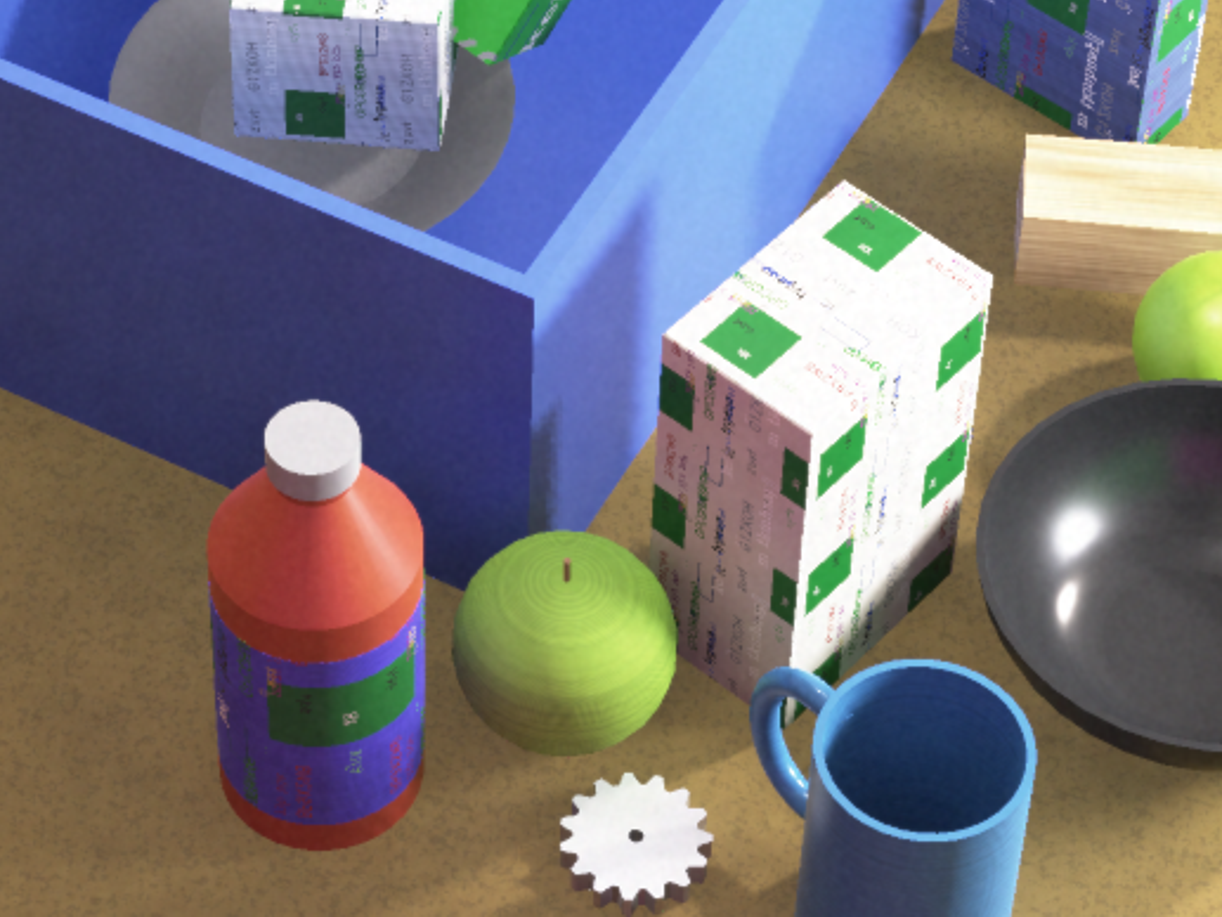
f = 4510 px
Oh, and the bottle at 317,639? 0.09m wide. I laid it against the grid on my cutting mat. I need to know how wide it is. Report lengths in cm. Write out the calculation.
True size ≈ 9.0 cm, as given
So the width is 9.0 cm.
